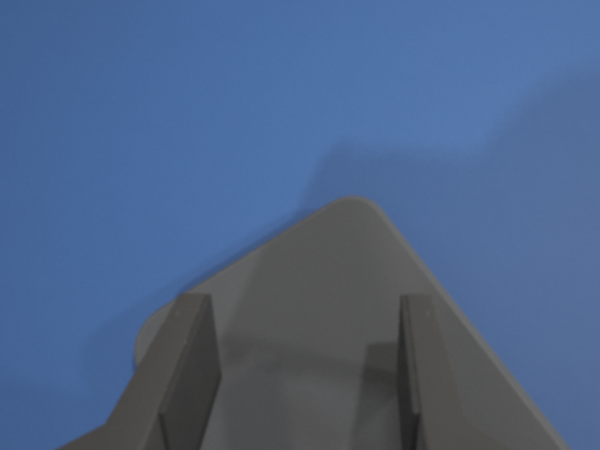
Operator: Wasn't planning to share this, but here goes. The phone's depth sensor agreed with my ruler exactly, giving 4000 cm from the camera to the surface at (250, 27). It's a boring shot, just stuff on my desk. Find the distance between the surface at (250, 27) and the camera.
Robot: About 19.7 cm, going by the photo. Is 4000 cm a typo?
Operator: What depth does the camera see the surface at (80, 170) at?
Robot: I'd estimate 18.2 cm.
